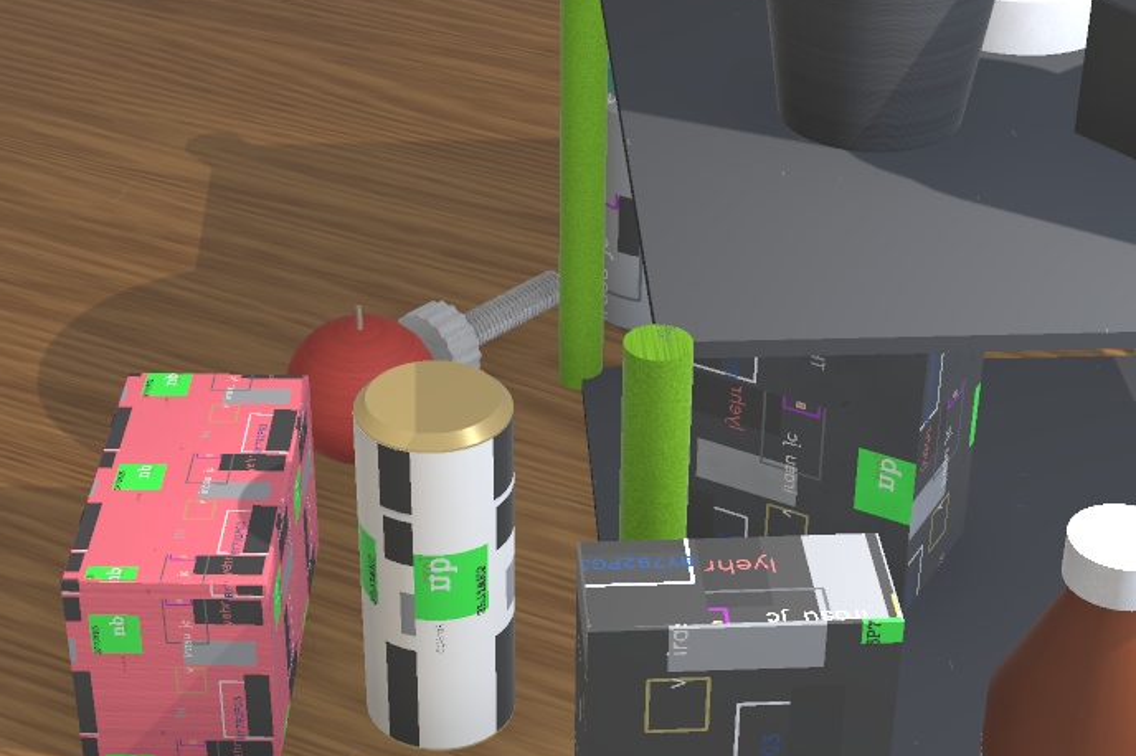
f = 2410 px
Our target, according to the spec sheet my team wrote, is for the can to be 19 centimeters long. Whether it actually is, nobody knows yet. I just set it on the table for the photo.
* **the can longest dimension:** 13.9 centimeters
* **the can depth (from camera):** 79.4 centimeters
